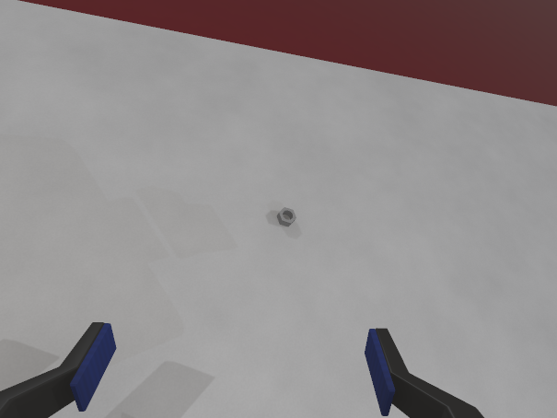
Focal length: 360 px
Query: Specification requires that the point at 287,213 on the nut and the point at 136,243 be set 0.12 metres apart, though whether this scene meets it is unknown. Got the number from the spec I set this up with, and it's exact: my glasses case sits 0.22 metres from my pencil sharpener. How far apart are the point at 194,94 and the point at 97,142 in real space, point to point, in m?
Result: 0.074 metres
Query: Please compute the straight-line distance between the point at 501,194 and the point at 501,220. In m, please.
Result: 0.028 metres
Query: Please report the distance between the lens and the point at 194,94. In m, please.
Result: 0.244 metres
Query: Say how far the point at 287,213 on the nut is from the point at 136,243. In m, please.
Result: 0.086 metres
